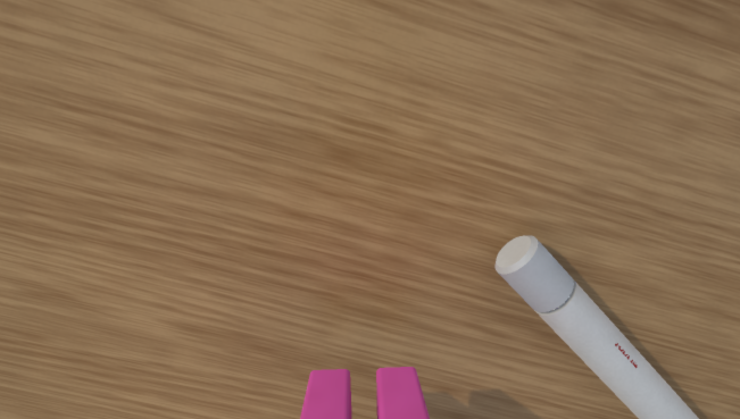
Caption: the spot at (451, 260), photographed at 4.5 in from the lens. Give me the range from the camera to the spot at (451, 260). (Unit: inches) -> 4.5 in
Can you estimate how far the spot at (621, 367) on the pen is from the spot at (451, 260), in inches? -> 1.8 in
